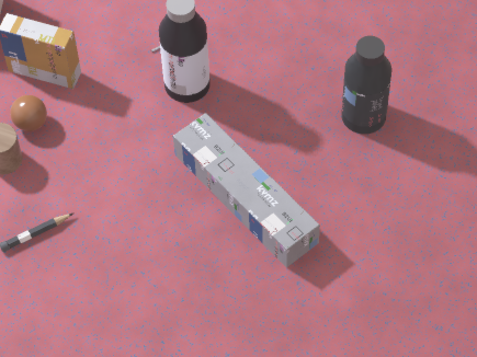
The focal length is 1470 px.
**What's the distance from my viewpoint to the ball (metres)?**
1.59 metres

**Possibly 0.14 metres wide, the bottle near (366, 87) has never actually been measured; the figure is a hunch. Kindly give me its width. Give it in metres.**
0.05 metres

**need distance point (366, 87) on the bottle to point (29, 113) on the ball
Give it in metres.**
0.37 metres

